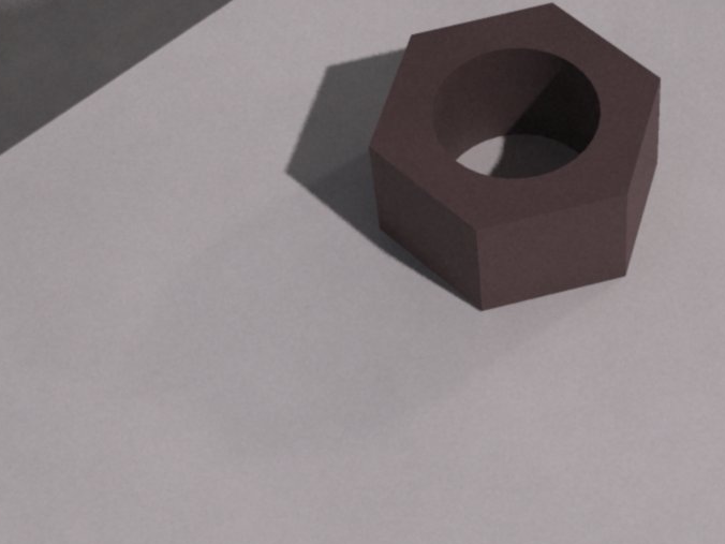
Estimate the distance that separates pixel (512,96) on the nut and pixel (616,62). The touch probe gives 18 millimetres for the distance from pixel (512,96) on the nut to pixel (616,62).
18 millimetres
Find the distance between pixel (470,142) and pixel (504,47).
~18 millimetres
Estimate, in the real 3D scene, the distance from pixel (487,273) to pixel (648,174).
~29 millimetres
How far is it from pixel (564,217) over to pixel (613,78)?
~23 millimetres
